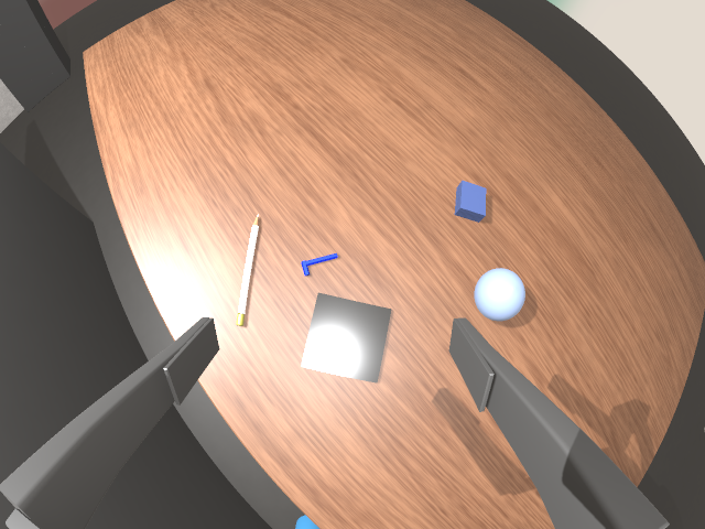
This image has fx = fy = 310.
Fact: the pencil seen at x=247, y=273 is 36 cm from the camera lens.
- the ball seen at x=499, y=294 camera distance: 33 cm
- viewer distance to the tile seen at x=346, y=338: 35 cm
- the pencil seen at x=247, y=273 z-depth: 36 cm
